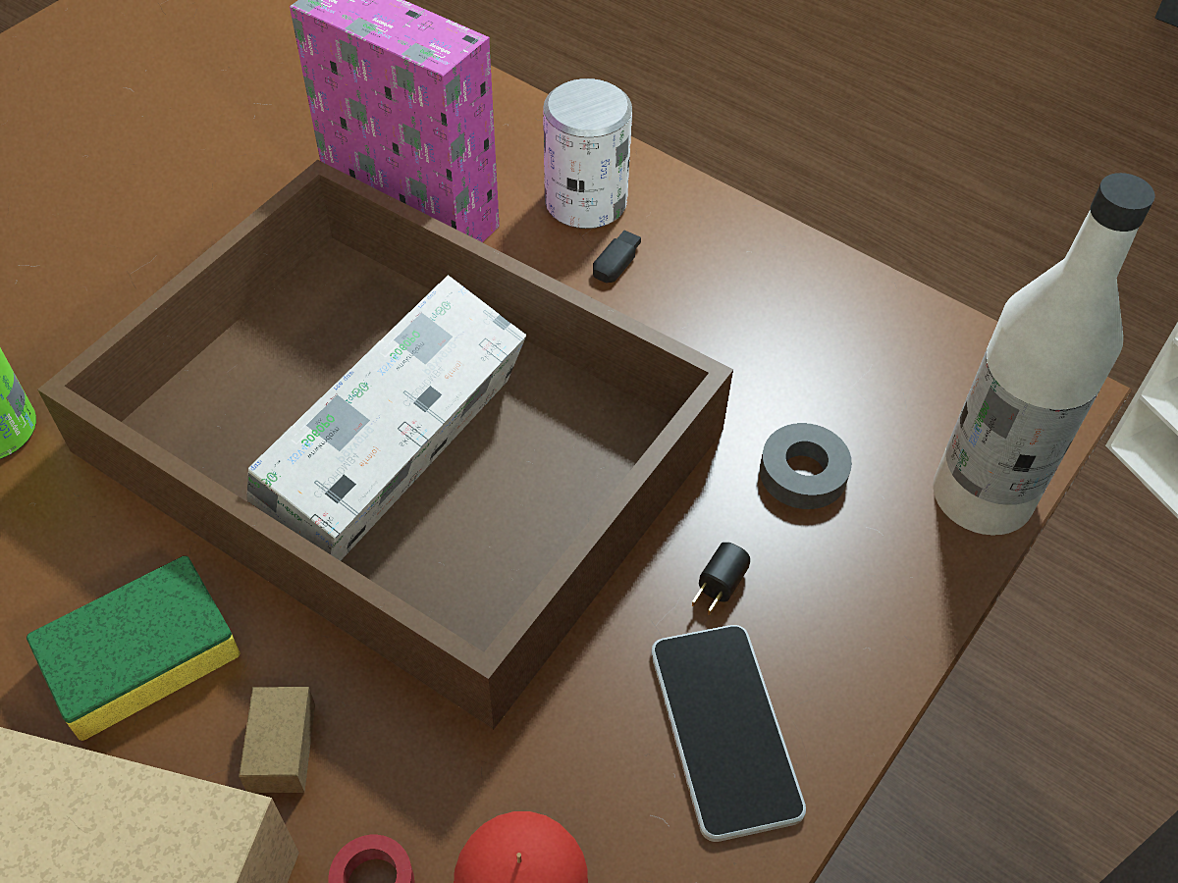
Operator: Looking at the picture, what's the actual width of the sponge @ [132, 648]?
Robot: 0.079 m
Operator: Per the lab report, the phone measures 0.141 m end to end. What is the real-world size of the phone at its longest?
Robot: 0.141 m
